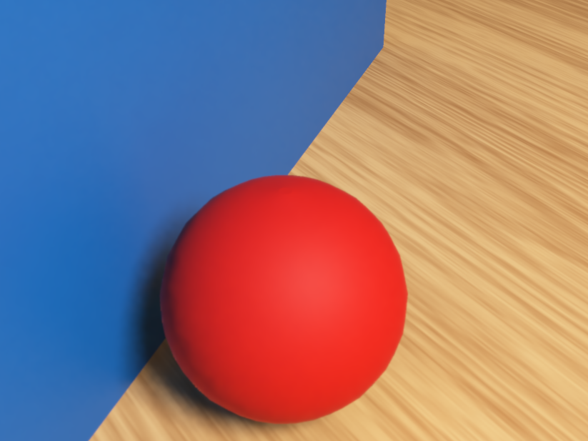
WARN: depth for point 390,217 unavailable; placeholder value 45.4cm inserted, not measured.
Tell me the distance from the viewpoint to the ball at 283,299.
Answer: 16cm
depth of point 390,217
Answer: 26cm
